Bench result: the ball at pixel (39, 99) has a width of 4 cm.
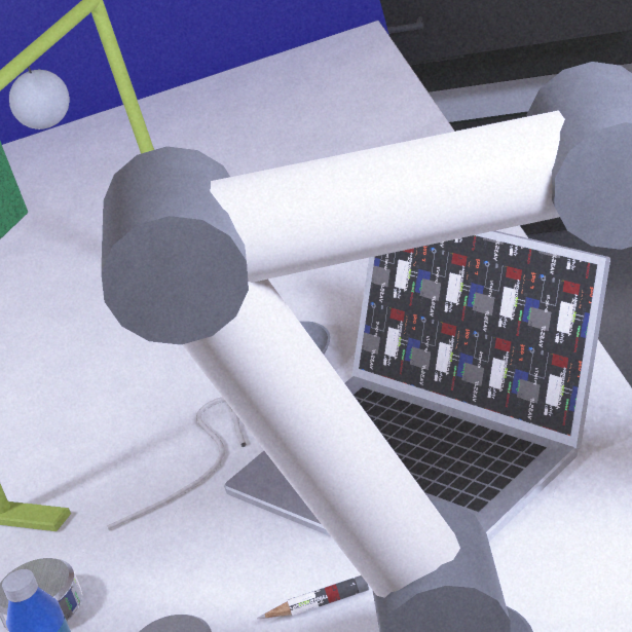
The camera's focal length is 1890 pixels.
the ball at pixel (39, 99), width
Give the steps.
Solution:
Actual size ≈ 4.0 cm (given)
No estimate is needed, so the answer is 4.0 cm.
